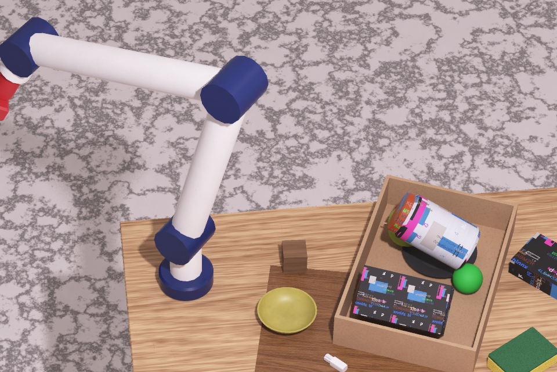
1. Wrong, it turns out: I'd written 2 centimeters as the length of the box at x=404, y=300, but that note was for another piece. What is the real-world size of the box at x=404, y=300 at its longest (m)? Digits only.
0.17
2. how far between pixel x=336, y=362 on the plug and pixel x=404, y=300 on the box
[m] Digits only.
0.17
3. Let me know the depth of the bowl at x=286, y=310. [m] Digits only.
3.23
